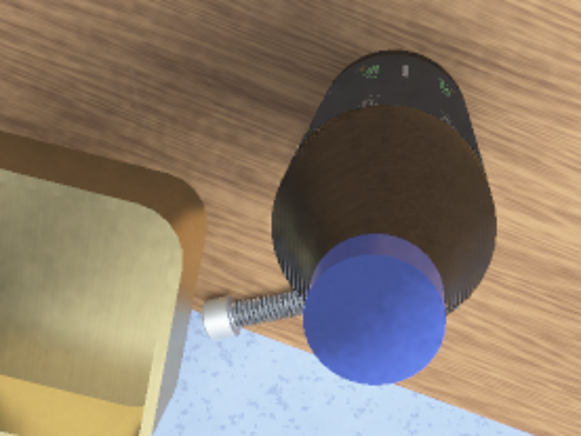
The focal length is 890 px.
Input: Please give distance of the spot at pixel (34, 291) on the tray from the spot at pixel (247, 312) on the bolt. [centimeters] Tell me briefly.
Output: Roughly 10 centimeters.
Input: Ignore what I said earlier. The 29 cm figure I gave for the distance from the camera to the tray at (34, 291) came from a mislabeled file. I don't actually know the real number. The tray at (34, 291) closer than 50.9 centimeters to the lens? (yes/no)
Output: yes
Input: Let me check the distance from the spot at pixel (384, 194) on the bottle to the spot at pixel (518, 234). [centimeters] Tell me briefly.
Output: Estimated: 18.4 centimeters.
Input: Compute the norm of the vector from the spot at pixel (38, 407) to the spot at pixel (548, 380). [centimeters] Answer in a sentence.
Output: I'd say 23.2 centimeters.
